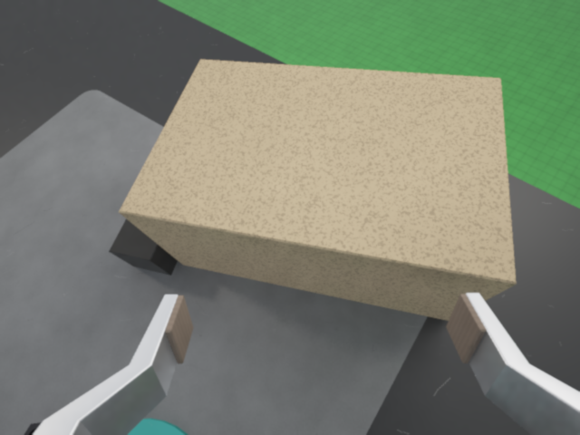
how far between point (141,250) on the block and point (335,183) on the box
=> 13.9 cm
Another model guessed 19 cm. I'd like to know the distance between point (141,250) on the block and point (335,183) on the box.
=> 13.9 cm
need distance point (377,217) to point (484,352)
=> 6.5 cm
